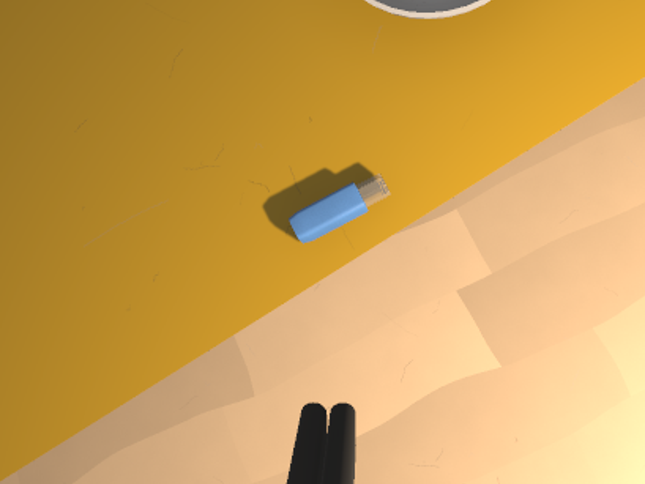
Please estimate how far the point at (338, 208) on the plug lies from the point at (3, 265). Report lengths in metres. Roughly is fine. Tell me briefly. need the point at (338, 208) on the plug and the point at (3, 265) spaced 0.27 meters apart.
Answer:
It comes to 0.21 meters.
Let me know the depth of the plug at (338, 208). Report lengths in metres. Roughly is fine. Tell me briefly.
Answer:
I'd say 0.33 meters.
